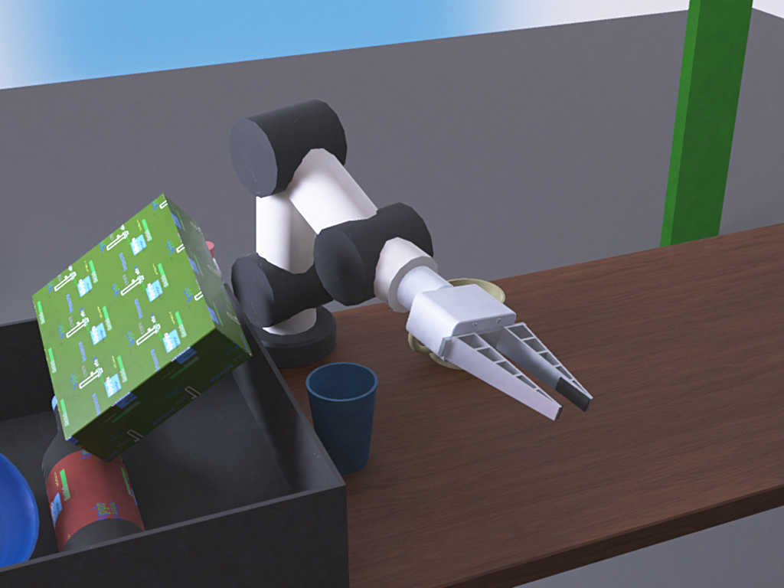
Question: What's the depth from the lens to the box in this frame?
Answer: 1.023 m

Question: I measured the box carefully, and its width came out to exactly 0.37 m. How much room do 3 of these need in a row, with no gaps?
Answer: 1.11 m

